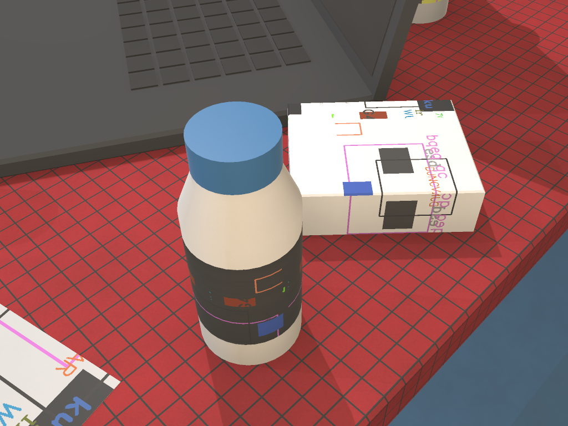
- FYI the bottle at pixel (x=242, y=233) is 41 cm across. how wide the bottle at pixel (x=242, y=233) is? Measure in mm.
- I think there's been a mix-up: it looks like 41 mm, not 41 cm.
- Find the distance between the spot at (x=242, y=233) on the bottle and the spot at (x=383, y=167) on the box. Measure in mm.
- 114 mm
